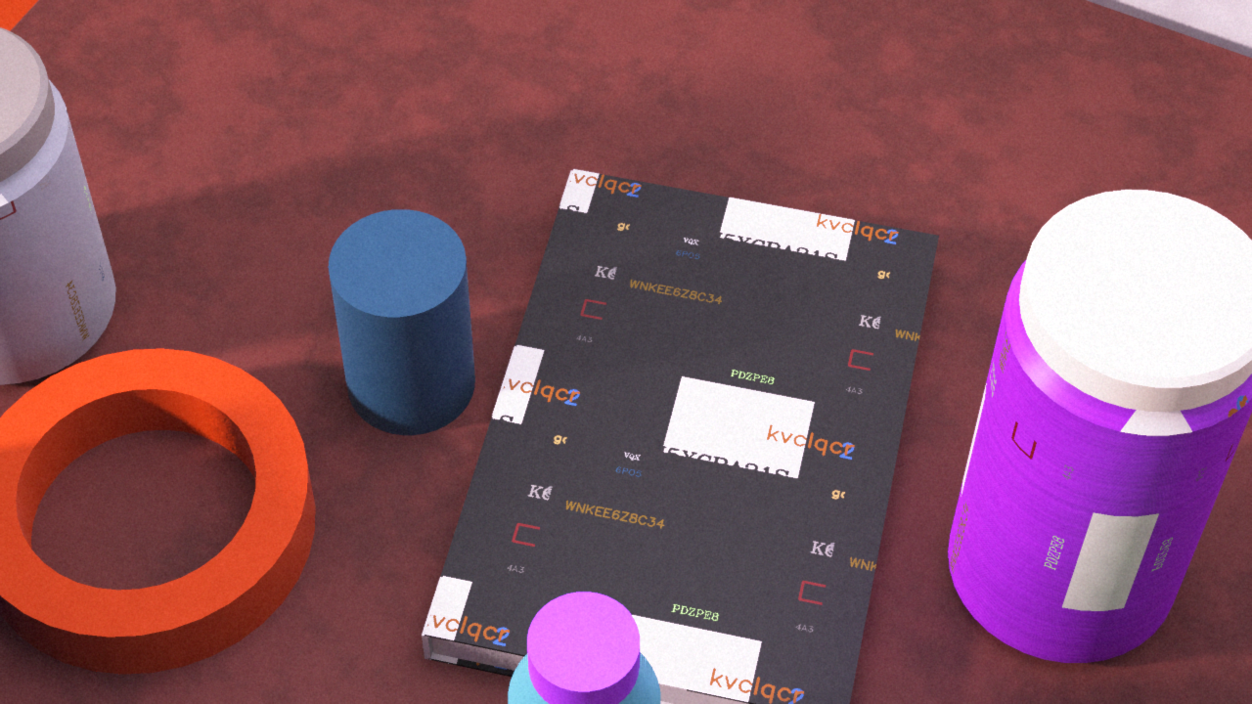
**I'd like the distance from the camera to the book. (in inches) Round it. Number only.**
29

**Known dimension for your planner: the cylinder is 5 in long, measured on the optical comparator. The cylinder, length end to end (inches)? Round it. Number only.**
5

